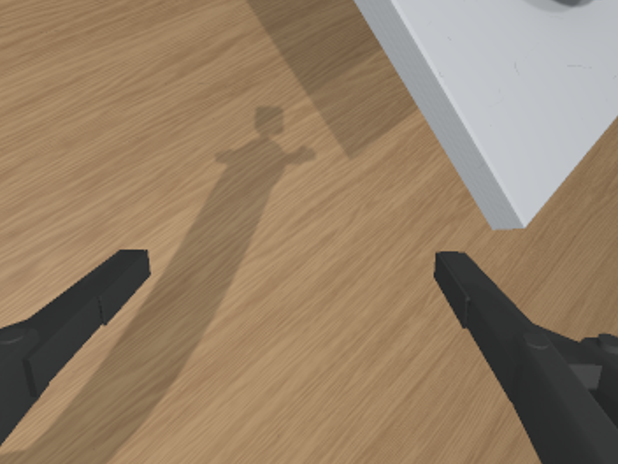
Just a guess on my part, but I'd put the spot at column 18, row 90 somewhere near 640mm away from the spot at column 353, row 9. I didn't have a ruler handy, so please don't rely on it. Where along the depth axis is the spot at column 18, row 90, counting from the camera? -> Approximately 888mm.
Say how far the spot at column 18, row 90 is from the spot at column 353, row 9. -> Approximately 992mm.
